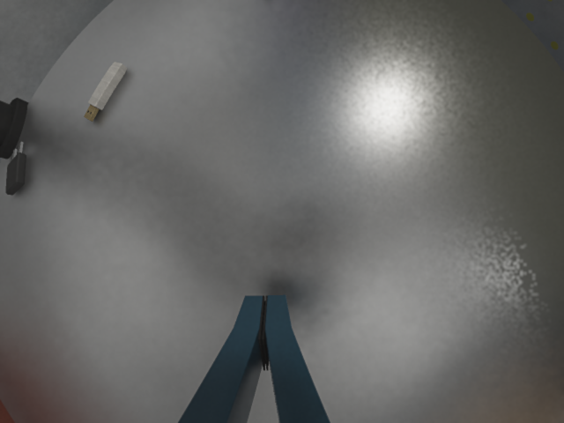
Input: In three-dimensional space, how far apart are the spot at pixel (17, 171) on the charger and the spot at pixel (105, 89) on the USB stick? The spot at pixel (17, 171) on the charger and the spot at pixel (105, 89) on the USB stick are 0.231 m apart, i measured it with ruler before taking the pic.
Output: 0.231 m
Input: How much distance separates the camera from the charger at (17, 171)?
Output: roughly 0.205 m
